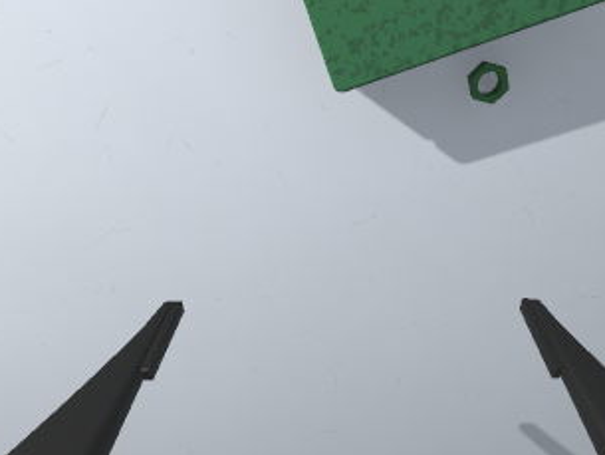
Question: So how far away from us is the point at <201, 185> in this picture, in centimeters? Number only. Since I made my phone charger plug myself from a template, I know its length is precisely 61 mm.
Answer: 21.5

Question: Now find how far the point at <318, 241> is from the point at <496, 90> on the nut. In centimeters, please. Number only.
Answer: 9.4

